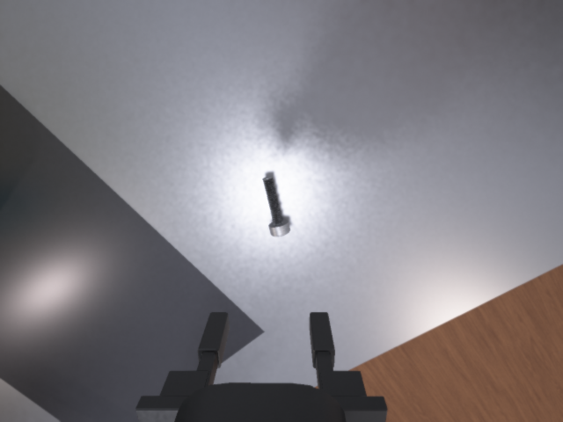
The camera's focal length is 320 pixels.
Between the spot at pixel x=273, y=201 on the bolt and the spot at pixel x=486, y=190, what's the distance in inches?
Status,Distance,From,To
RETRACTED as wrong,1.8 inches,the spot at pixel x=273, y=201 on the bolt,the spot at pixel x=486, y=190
8.9
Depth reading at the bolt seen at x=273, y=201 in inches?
13.5
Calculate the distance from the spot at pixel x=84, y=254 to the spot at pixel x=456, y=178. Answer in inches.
17.2
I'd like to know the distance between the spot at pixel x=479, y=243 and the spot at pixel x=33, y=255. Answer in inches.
20.8
